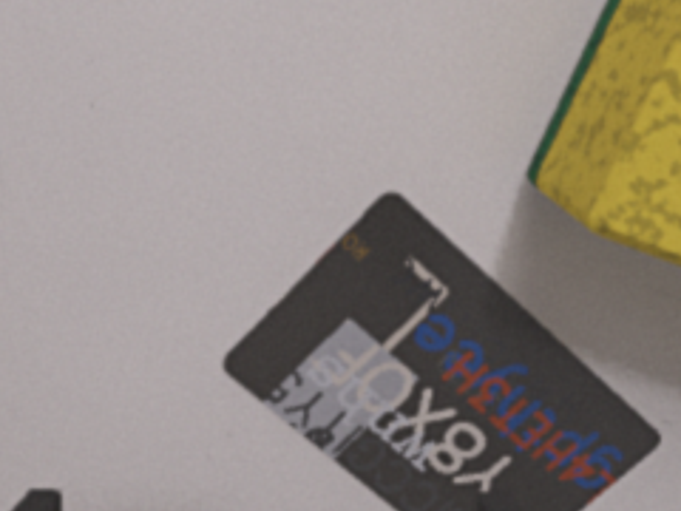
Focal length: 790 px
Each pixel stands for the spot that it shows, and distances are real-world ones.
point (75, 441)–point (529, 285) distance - 10.6cm
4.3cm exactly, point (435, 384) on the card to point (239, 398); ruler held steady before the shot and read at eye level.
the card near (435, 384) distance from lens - 17.4cm
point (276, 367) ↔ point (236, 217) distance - 3.4cm
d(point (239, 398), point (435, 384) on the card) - 4.3cm
